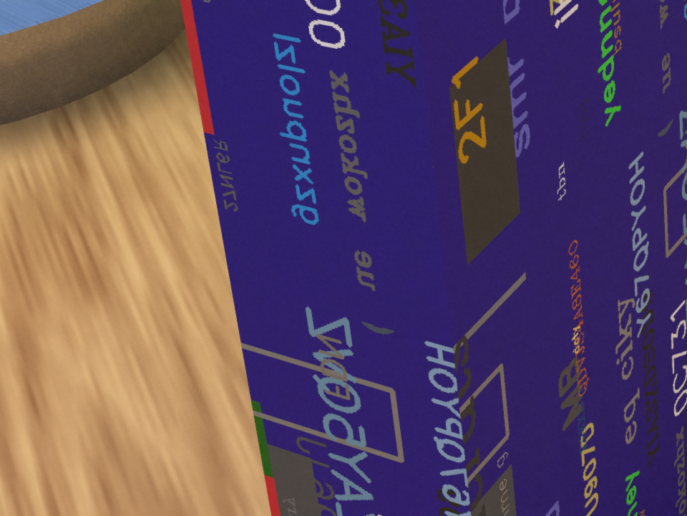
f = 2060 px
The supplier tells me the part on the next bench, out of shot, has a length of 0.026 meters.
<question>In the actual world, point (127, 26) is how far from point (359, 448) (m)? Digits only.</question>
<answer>0.341</answer>
